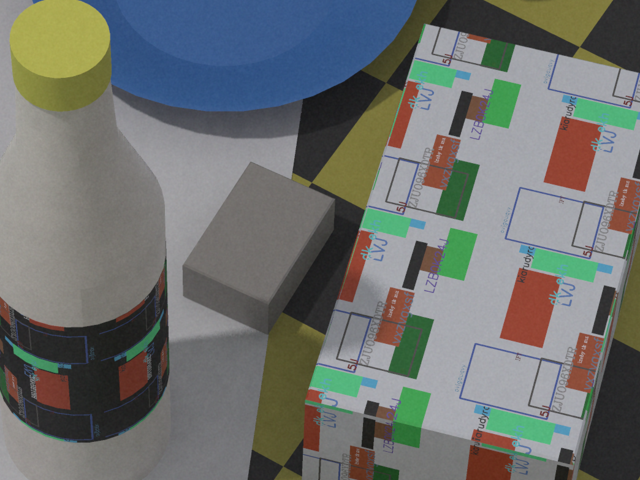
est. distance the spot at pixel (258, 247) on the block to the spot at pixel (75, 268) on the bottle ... 16.3 cm
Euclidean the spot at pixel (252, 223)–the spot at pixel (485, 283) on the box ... 10.2 cm
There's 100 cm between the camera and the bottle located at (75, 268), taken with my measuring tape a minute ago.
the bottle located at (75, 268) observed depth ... 100 cm
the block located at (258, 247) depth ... 114.9 cm
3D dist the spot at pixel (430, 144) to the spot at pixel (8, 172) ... 19.2 cm
